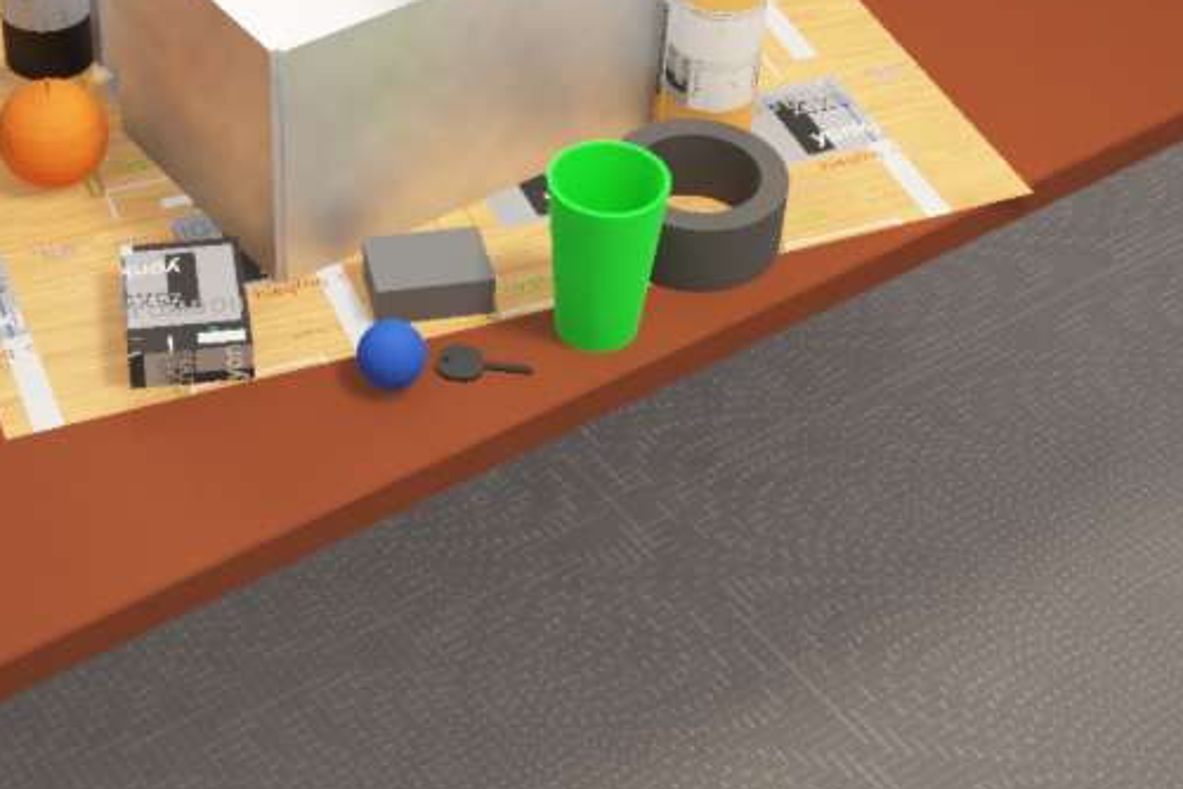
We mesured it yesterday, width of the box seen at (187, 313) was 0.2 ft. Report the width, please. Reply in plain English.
The answer is 0.2 ft.
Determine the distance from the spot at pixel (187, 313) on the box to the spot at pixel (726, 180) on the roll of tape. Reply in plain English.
I get 1 ft.
